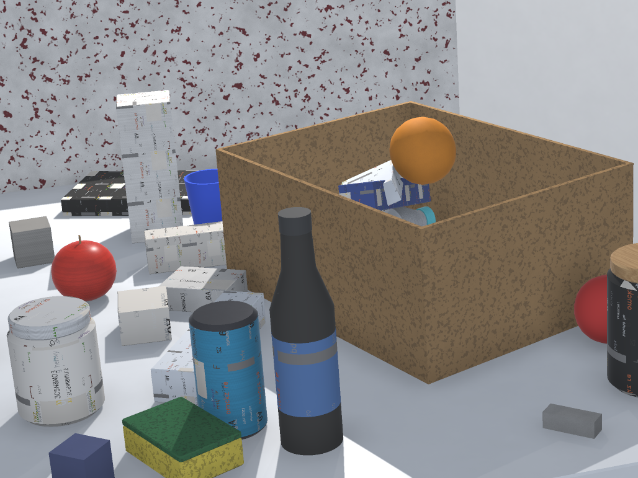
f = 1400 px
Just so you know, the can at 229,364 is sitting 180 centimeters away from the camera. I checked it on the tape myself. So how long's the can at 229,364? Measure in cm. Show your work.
Distance from the camera ≈ 180.0 cm, as given
Edges: (222, 301), (233, 427)
Apparent size = √((233 - 222)² + (427 - 301)²) = 126 px
Real size = distance from the camera × apparent size / focal length = 180.0 × 126 / 1400 = 16.2 cm
